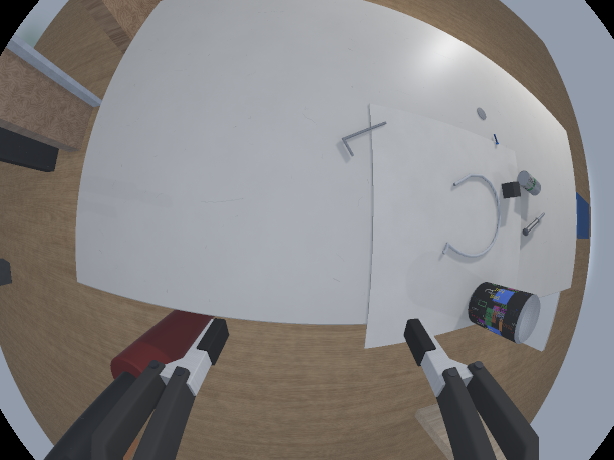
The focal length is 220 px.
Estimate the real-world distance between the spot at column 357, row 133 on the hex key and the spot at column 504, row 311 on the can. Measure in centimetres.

31.4cm

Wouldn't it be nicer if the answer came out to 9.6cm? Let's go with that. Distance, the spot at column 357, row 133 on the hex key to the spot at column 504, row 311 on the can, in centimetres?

31.4cm

